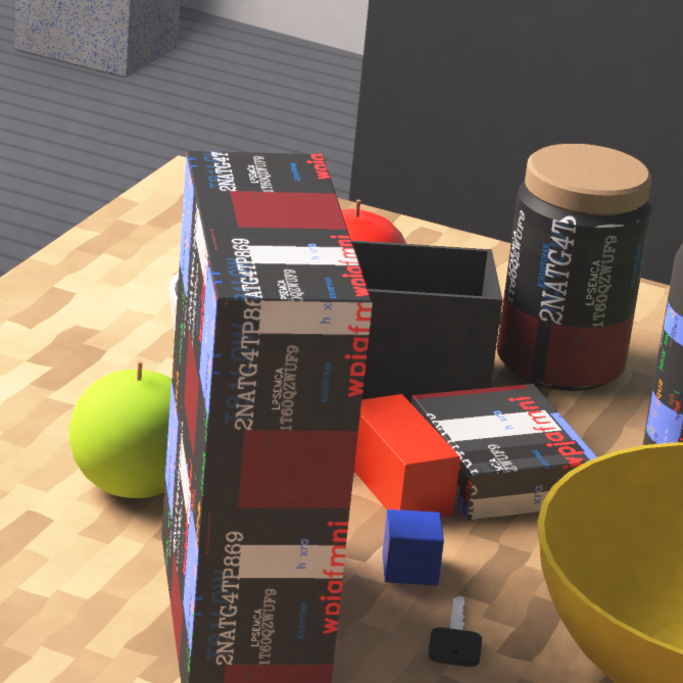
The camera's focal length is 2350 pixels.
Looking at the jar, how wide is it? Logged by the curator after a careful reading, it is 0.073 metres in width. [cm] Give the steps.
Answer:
Real size ≈ 7.3 cm (from the question)
There's nothing to calculate: the width is 7.3 cm.
